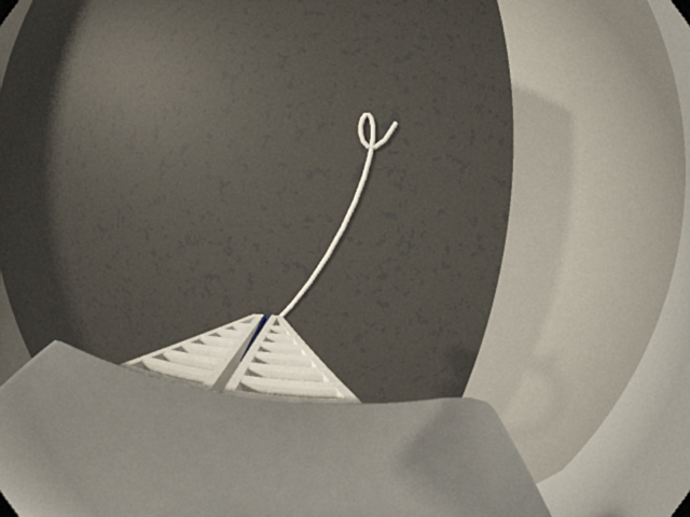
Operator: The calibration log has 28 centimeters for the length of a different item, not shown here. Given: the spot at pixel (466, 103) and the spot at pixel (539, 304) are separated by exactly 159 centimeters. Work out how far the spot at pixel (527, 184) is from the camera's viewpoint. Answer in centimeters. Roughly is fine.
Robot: 105
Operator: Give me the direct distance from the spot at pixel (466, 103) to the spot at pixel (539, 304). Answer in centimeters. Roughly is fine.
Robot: 159
